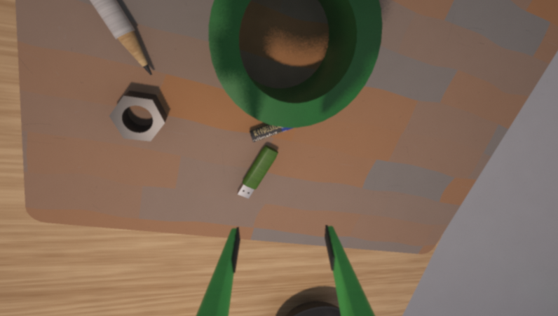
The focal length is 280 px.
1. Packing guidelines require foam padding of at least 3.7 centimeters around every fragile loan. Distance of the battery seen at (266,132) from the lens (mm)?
237
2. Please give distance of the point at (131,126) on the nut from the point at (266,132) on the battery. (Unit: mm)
104
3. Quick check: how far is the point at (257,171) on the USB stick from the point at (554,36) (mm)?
310
